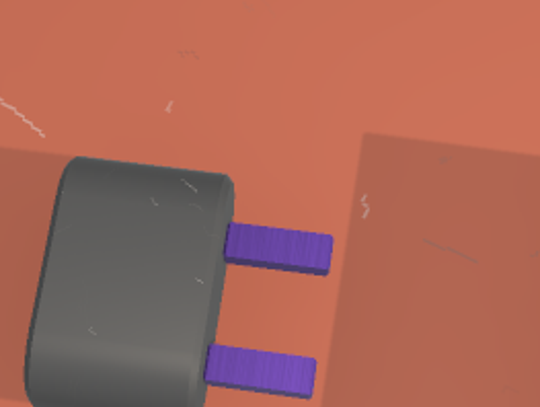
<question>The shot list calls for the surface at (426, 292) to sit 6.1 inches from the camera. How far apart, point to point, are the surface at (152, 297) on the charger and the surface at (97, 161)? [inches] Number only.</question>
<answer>1.1</answer>
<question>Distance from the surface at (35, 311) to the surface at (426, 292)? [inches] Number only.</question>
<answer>2.8</answer>
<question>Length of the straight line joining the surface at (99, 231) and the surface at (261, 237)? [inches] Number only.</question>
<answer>1.1</answer>
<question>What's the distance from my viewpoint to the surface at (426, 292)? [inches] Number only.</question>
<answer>9.6</answer>
